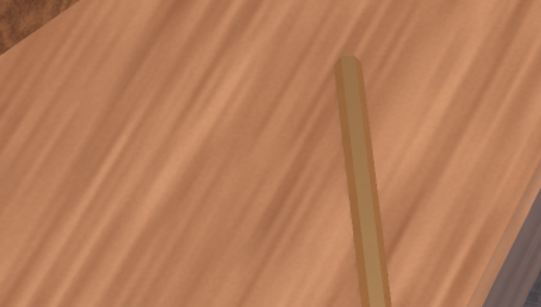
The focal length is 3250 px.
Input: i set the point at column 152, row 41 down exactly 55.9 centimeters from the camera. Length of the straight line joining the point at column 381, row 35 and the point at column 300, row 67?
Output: 1.6 centimeters.
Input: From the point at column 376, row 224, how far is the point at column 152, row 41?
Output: 5.9 centimeters.
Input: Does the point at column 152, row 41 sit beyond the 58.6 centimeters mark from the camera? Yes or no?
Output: No.
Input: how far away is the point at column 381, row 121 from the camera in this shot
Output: 54.5 centimeters.
